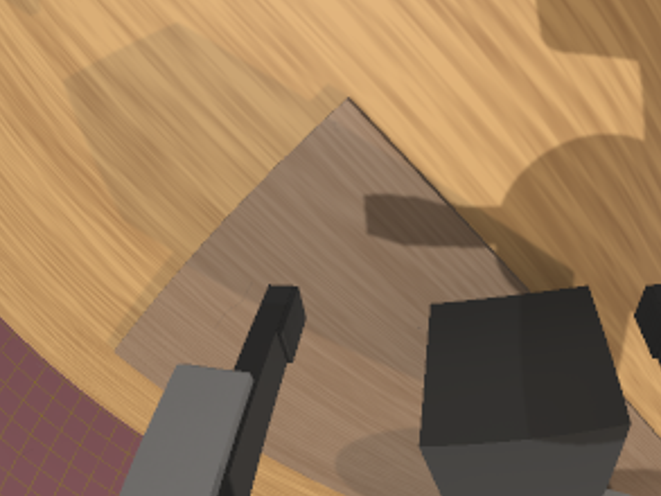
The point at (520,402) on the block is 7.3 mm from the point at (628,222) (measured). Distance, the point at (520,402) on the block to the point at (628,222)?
Roughly 7.3cm. The 7.3 mm figure must have the wrong number or unit.
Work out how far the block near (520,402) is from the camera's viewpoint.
About 11.2cm.
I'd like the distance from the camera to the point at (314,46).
About 11.6cm.
